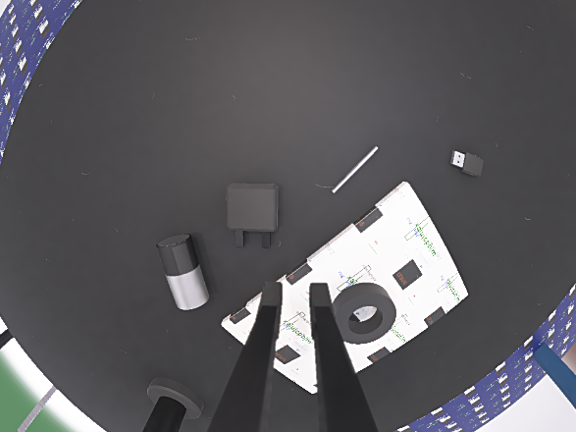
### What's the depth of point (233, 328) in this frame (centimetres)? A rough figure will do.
22 centimeters

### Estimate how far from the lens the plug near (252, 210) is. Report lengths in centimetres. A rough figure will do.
19 centimeters

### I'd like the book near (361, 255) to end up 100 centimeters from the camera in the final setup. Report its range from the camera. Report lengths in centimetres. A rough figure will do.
20 centimeters

